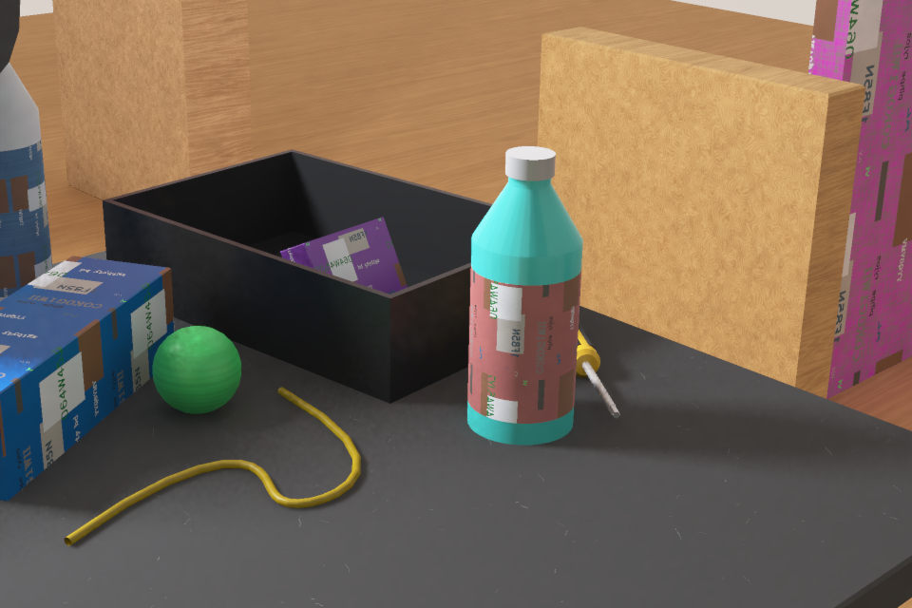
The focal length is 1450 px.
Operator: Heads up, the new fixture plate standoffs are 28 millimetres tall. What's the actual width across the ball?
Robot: 55 millimetres
